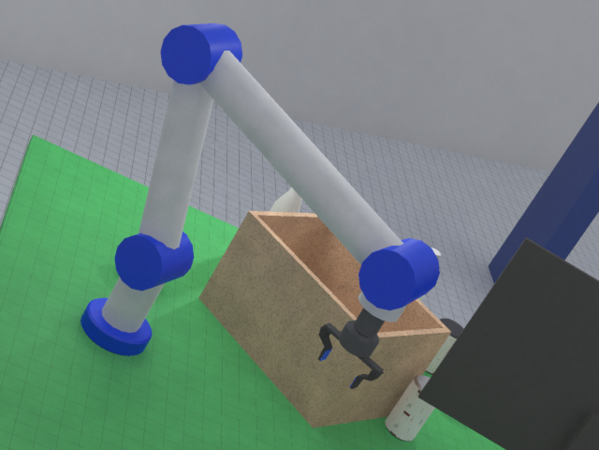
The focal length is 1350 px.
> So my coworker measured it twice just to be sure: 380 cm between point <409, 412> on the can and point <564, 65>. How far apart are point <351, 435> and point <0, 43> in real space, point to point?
~240 cm
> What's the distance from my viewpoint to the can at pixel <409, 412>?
~218 cm
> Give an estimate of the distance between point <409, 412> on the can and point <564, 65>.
380 cm
